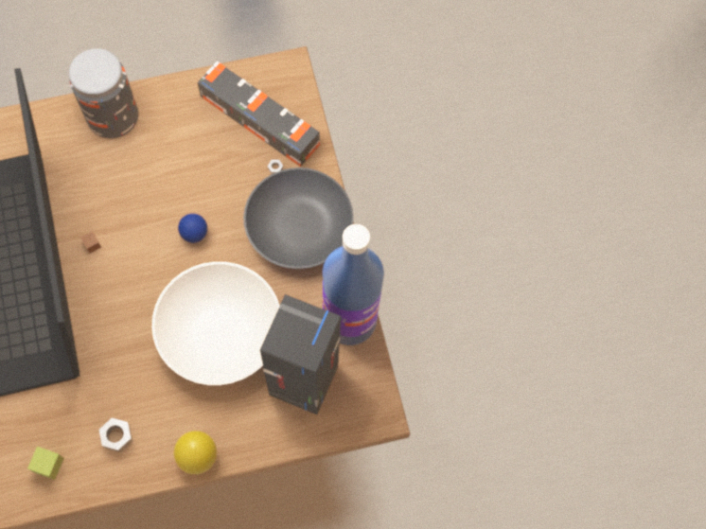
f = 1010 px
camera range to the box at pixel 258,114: 149 cm
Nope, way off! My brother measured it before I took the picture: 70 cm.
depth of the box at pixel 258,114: 70 cm
